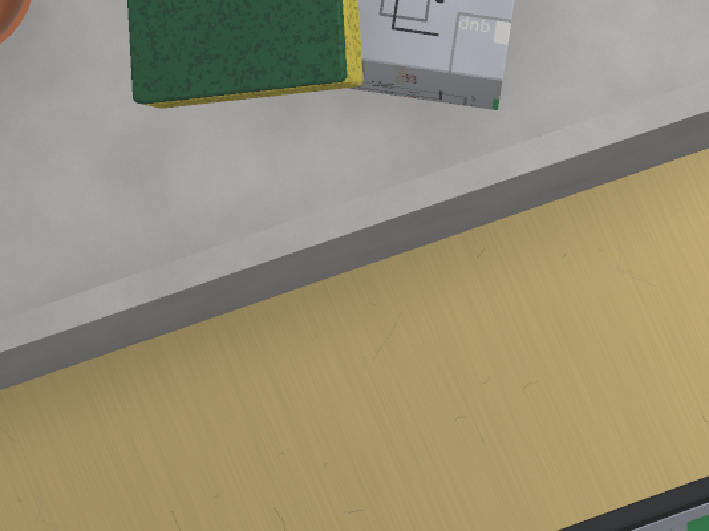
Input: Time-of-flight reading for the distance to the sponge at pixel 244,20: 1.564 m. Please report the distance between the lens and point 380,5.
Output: roughly 1.604 m
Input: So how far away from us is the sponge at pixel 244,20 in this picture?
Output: 1.564 m
